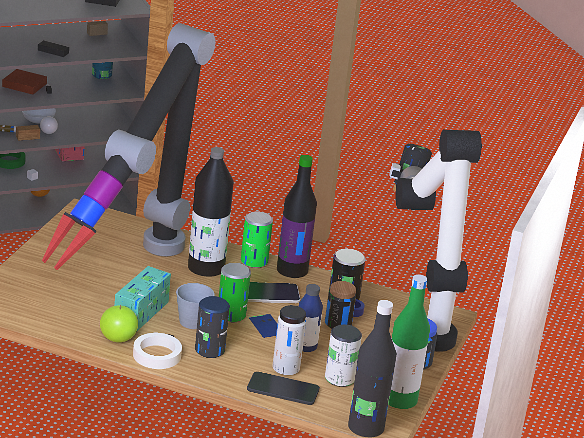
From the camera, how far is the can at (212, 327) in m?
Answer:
3.61
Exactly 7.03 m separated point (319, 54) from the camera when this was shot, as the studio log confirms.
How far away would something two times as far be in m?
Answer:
14.06
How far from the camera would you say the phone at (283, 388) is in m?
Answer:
3.57
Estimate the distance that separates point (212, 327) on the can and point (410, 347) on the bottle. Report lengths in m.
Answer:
0.43
